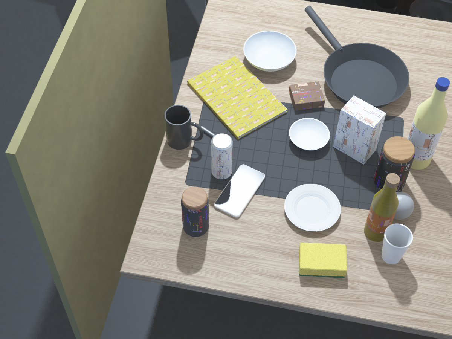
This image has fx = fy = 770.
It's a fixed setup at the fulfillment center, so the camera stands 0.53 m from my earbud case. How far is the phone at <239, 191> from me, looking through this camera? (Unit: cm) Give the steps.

Real size ≈ 7.4 cm
Edges: (228, 183), (251, 198)
Apparent size = sqrt((251 - 228)^2 + (198 - 183)^2) = 27 px
Depth = focal length * real size / apparent size = 770 * 7.4 / 27 = 211.0 cm
